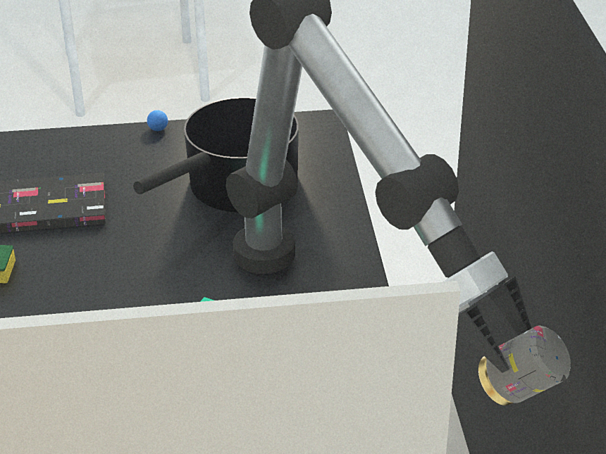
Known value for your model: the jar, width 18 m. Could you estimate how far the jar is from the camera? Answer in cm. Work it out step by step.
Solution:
18 m can't be right, so I'll go by the picture.
Physical span ≈ 8.0 cm
Edges: (510, 339), (537, 393)
Span in the image = √((537 − 510)² + (393 − 339)²) = 60 px
Focal length ≈ 1260 px
Depth = focal length × physical span ÷ span in the image = 1260 × 8.0 ÷ 60 = 168.0 cm
